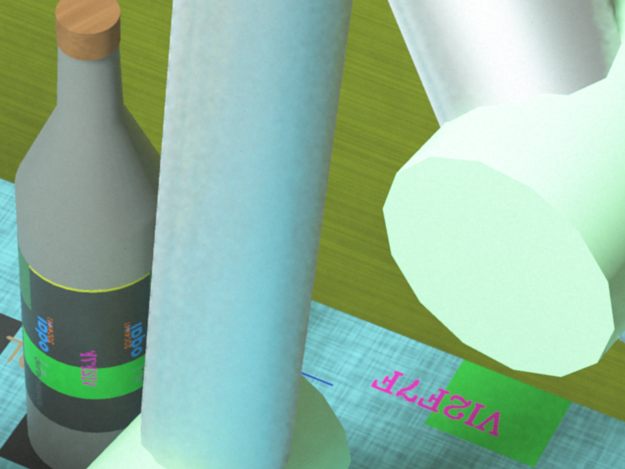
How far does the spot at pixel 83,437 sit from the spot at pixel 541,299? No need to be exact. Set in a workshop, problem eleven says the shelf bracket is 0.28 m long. around 0.6 m
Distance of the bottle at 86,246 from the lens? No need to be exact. around 1.56 m
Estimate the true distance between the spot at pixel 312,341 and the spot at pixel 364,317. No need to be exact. around 0.46 m
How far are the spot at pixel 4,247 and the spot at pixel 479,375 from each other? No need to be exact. around 0.28 m
